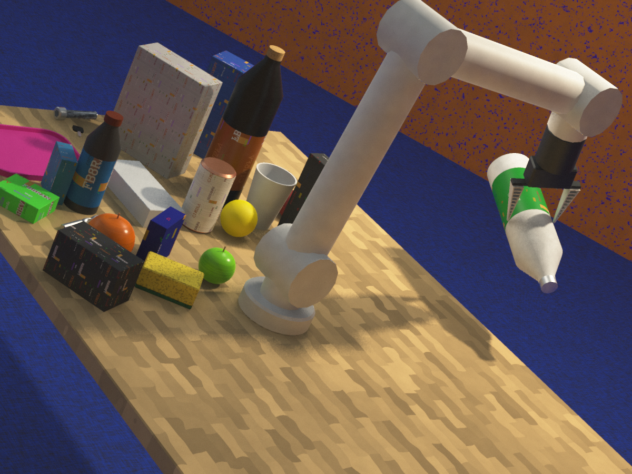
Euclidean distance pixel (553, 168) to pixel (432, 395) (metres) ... 0.47
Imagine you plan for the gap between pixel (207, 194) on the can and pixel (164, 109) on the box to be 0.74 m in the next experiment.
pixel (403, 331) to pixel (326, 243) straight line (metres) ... 0.31
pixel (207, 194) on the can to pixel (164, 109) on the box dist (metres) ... 0.24
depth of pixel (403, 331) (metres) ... 2.5
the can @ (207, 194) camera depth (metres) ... 2.47
